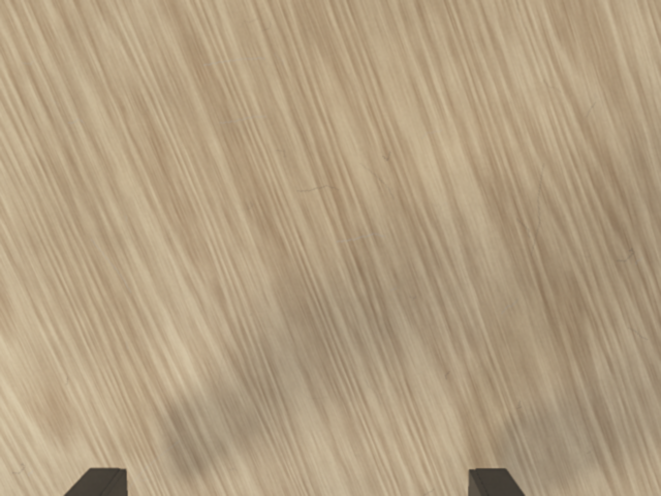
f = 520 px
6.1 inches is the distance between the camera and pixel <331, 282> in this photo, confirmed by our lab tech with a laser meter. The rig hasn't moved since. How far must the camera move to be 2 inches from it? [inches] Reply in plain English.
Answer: That would be 4.1 inches.
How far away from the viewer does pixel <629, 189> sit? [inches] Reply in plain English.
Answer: Depth: 5.8 inches.
